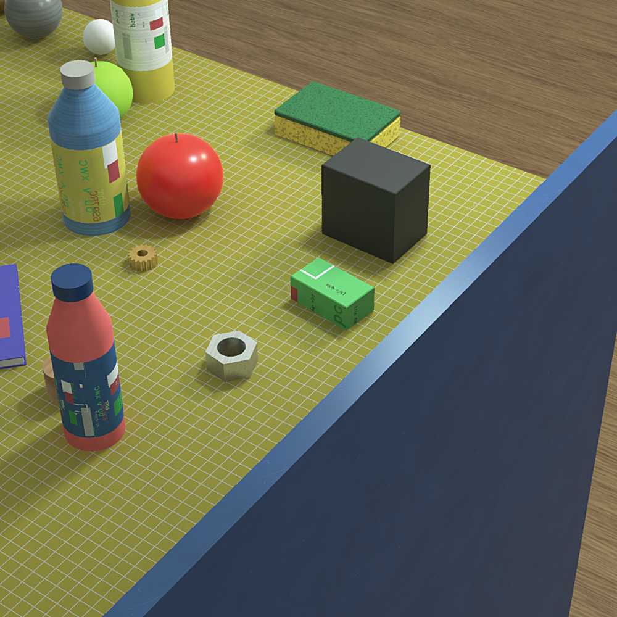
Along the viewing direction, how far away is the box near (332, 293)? 1.206 meters
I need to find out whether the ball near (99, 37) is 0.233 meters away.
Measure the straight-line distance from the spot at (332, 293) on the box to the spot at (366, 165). 0.135 meters
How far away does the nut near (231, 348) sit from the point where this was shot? 1.179 meters
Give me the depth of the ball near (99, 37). 1.564 meters
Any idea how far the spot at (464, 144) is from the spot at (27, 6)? 1.504 meters
